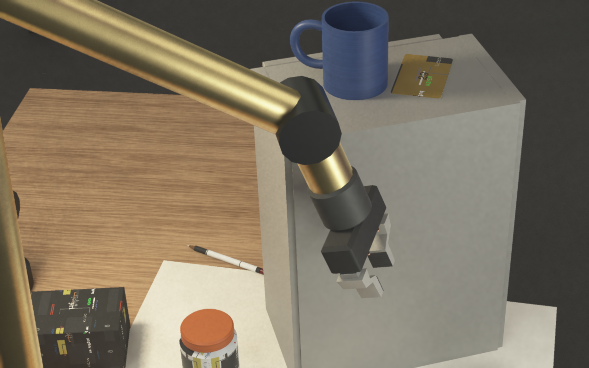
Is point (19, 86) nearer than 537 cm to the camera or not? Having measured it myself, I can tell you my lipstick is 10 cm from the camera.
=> yep
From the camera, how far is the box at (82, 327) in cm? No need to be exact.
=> 137 cm
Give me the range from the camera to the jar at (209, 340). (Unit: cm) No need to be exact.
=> 129 cm
